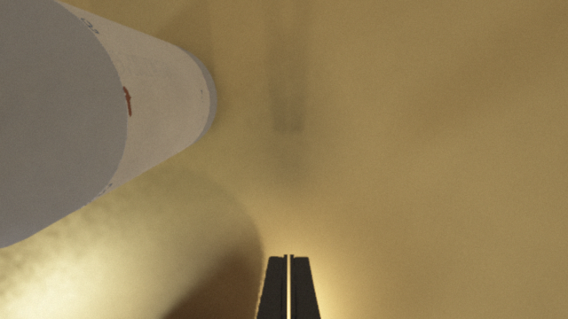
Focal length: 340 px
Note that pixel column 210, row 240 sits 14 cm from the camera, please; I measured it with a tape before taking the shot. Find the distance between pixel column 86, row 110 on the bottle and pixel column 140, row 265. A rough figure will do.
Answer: It comes to 11 cm.
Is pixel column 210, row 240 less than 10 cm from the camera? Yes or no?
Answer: no
